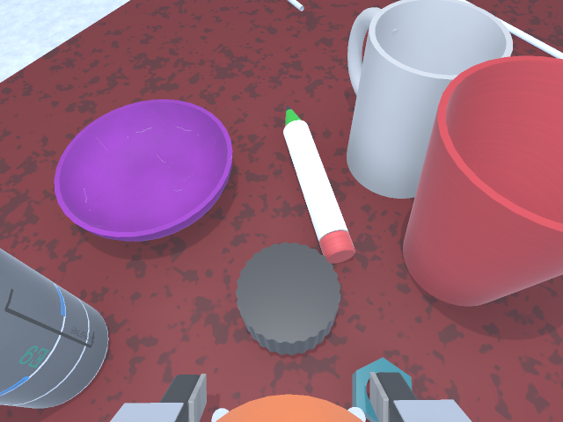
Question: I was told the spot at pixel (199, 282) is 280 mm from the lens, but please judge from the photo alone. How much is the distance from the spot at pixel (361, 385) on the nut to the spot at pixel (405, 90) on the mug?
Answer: 141 mm

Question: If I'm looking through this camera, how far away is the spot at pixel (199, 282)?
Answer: 215 mm

